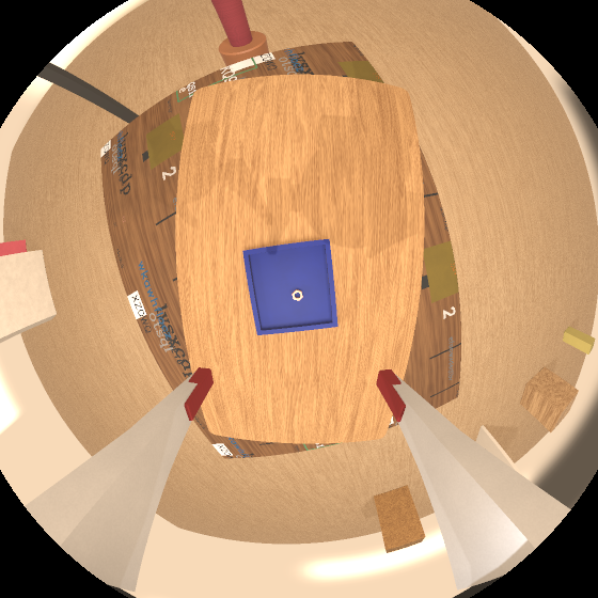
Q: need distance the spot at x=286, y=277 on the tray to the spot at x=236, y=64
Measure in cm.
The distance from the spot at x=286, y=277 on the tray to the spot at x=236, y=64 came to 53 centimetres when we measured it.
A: 53 centimetres
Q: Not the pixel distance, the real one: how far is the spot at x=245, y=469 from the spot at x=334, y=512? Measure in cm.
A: 175.7 centimetres
